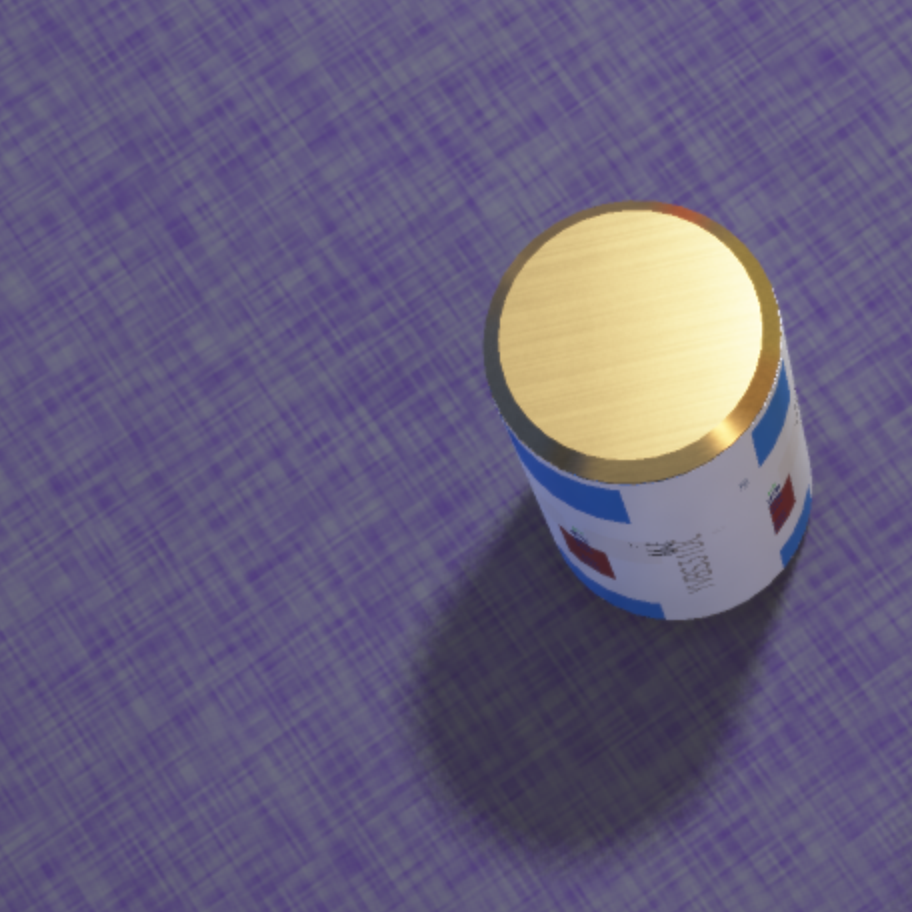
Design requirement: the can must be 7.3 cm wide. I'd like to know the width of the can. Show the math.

Depth: about 82.2 cm
Edges: (517, 452), (791, 369)
Size in pixels = sqrt((791 - 517)^2 + (452 - 369)^2) = 286 px
Focal length: about 3750 px
Actual size = depth * size in pixels / focal length = 82.2 * 286 / 3750 = 6.3 cm
